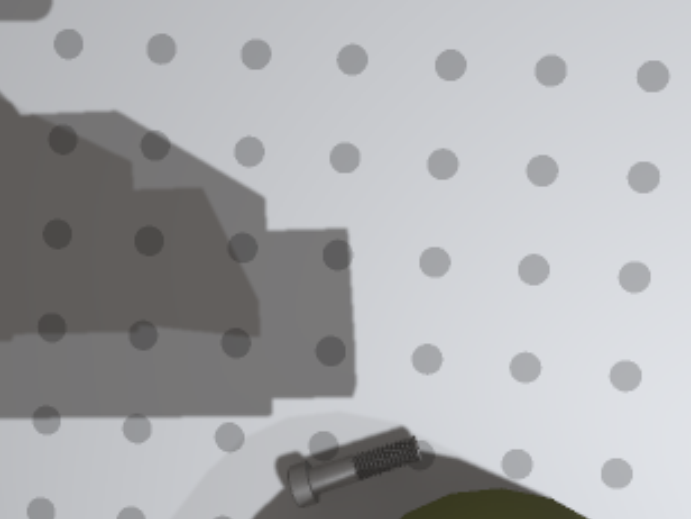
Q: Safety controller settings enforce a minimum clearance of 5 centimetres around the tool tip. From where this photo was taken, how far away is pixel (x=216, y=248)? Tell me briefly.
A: Somewhere near 19.9 centimetres.
